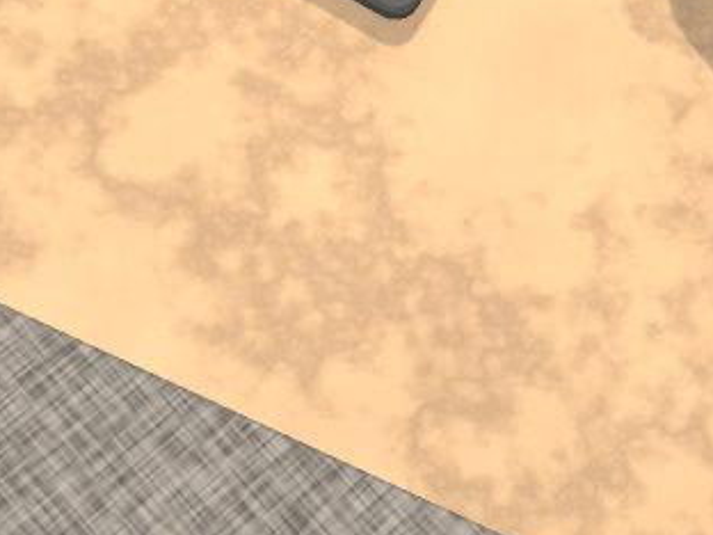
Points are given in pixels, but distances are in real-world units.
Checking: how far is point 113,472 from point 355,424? 9 centimetres
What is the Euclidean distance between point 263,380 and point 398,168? 10 centimetres
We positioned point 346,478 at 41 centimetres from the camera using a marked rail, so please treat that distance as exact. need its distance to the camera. 41 centimetres
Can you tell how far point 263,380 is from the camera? 42 centimetres
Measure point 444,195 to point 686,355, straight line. 11 centimetres
